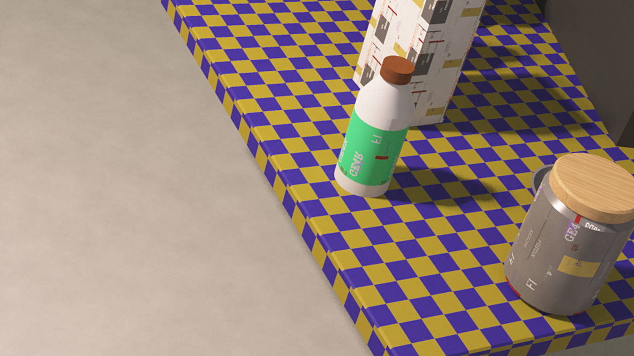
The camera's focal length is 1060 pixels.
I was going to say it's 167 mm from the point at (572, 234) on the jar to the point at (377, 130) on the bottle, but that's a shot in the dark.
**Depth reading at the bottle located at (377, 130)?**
Approx. 987 mm

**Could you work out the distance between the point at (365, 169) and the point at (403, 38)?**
Approx. 168 mm

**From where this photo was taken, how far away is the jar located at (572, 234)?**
Approx. 903 mm

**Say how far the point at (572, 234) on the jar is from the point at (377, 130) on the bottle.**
Approx. 205 mm

